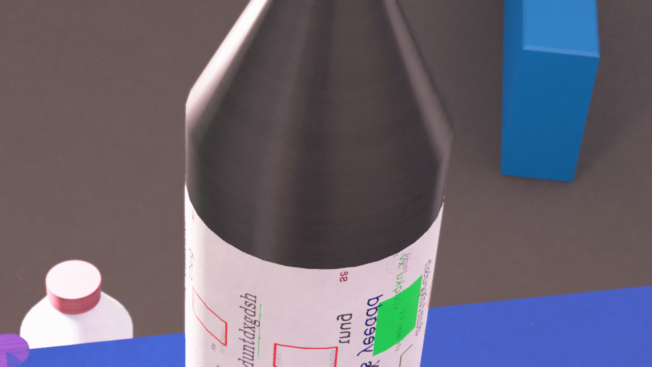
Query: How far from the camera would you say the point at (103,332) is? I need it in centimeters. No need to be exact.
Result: Roughly 88 cm.
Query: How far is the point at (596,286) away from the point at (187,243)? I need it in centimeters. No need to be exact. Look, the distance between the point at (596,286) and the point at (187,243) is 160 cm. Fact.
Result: Straight line: 160 cm.
